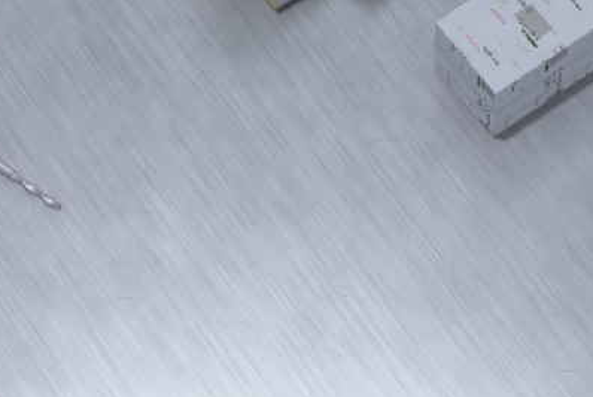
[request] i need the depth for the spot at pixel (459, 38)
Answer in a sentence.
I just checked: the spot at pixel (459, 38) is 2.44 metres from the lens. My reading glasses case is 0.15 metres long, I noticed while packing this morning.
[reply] The distance between the lens and the spot at pixel (459, 38) is 2.44 metres.
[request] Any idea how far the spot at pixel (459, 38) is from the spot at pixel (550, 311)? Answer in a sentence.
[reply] Measured point to point, the spot at pixel (459, 38) and the spot at pixel (550, 311) are 0.26 metres apart.
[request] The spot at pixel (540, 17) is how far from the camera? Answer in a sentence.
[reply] The camera sees the spot at pixel (540, 17) at a depth of 2.45 metres.
